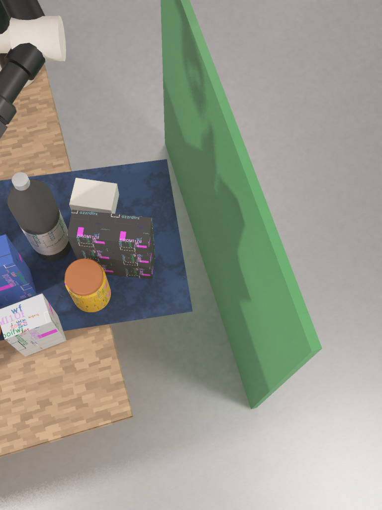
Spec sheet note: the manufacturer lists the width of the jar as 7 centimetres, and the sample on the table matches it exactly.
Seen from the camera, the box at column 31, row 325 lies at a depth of 94.4 centimetres.
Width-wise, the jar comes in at 7 centimetres.
